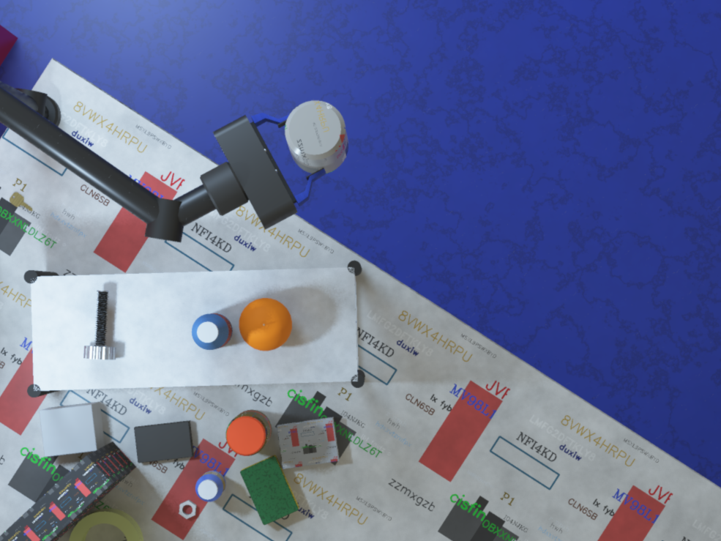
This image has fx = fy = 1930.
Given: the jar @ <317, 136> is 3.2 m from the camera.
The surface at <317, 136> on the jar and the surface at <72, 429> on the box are 0.8 m apart.
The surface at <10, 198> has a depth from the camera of 3.71 m.
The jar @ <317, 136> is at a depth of 3.2 m.
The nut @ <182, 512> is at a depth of 3.69 m.
